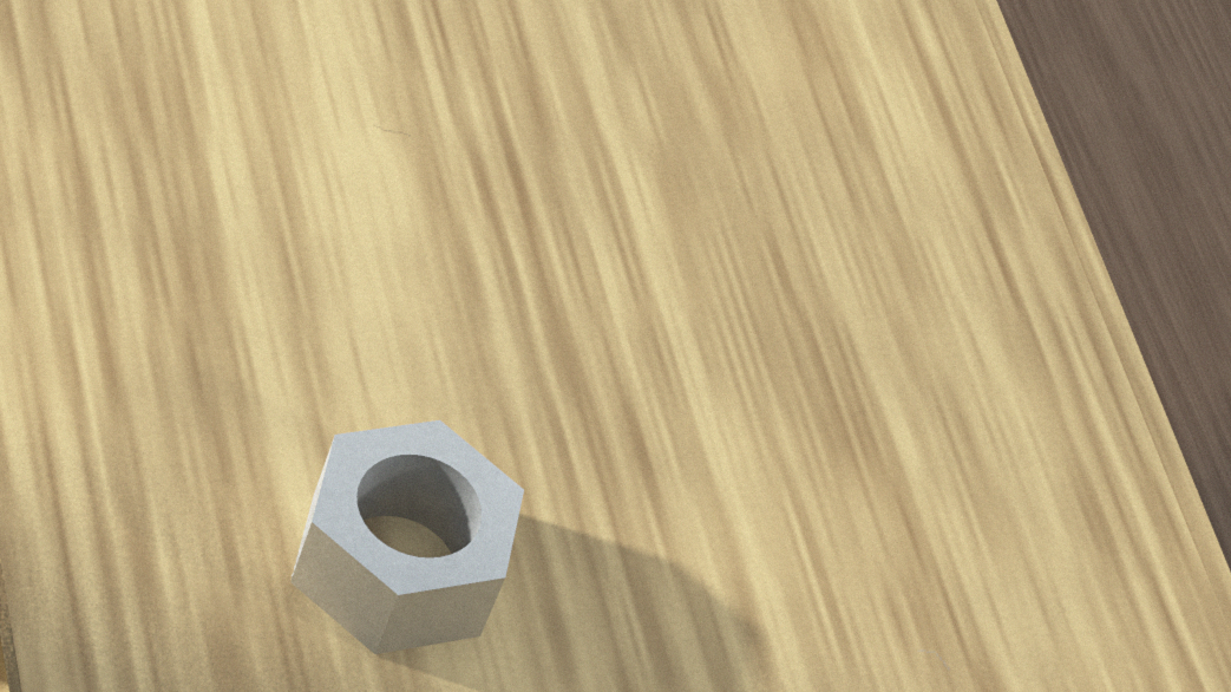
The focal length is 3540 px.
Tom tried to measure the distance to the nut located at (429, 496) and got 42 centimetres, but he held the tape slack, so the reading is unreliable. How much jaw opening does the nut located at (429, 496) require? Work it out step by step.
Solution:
Distance from the camera ≈ 45.1 cm
Endpoints: (309, 510), (507, 564)
Apparent span = sqrt((507 - 309)^2 + (564 - 510)^2) = 205 px
Physical span = distance from the camera * apparent span / focal length = 45.1 * 205 / 3540 = 2.6 cm
